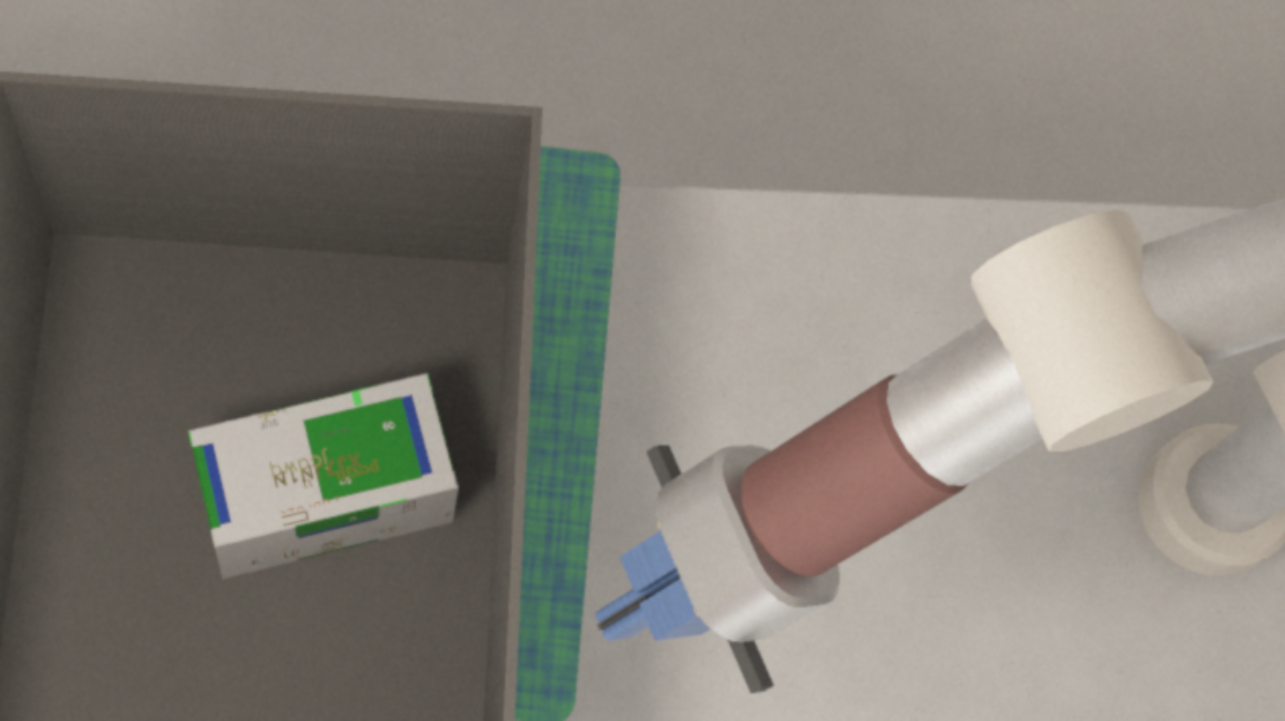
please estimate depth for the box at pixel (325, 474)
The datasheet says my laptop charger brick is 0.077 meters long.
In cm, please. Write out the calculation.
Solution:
True size ~ 12.4 cm
Opposite edges: (204, 504), (446, 446)
Size in pixels = sqrt((446 - 204)**2 + (504 - 446)**2) = 249 px
Focal length ~ 2440 px
Depth = focal length * true size / size in pixels = 2440 * 12.4 / 249 = 121.5 cm
